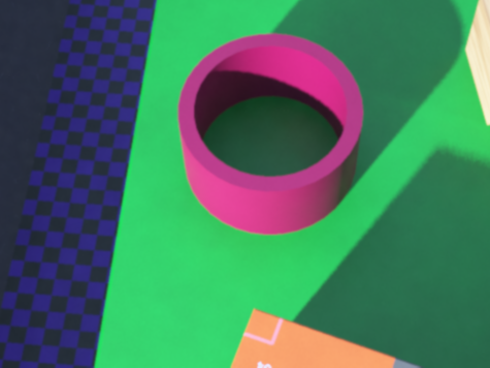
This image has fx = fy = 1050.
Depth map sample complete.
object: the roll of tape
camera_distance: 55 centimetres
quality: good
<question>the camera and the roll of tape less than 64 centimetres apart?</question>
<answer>Yes</answer>
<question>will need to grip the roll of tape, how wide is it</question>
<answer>8 centimetres wide.</answer>
